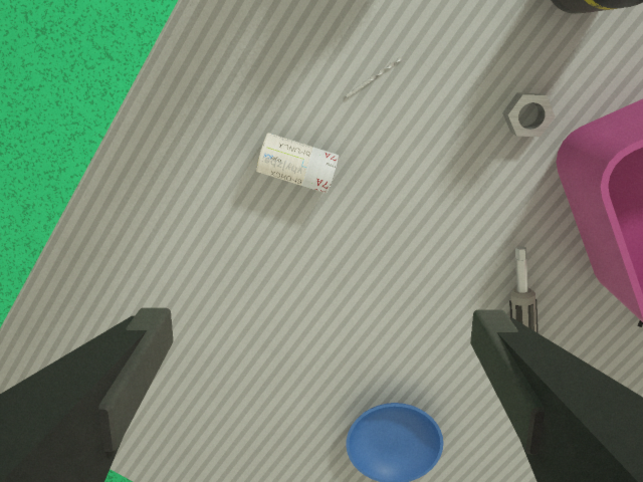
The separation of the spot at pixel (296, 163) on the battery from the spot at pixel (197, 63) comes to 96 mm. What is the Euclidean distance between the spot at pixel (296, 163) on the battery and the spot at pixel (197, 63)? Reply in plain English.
I get 96 mm.
